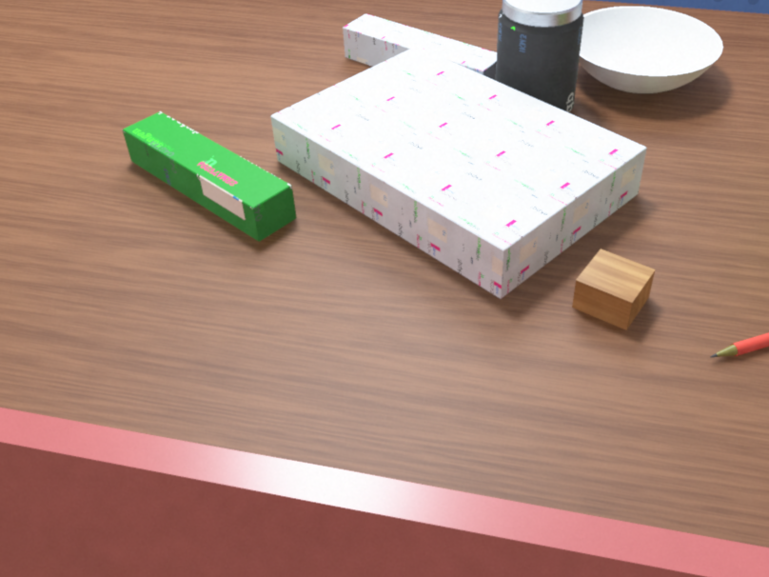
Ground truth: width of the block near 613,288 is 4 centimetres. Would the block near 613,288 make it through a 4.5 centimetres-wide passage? yes
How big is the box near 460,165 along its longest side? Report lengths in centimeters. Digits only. 23.3
